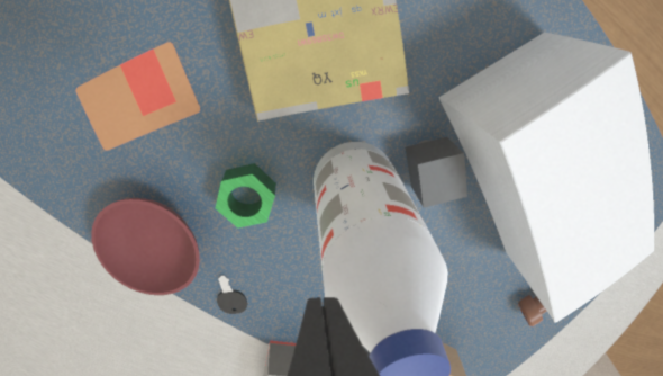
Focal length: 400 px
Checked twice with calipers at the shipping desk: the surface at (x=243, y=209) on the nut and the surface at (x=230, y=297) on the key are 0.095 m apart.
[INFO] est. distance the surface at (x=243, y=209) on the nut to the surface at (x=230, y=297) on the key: 0.095 m
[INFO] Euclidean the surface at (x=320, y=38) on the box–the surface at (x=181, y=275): 0.214 m
